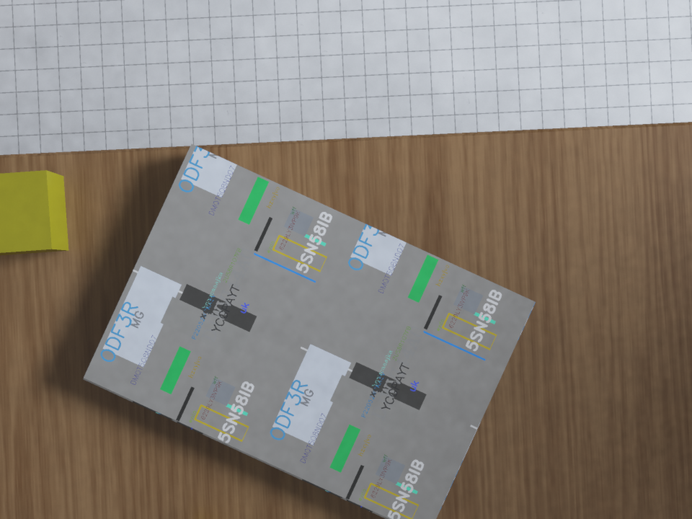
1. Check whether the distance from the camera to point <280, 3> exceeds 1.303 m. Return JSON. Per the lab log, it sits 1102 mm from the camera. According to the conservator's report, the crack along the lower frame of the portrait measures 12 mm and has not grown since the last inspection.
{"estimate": false}
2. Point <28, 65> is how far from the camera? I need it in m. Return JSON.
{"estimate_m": 1.102}
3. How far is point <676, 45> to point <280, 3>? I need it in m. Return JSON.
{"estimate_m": 0.337}
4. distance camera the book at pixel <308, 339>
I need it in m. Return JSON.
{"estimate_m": 0.564}
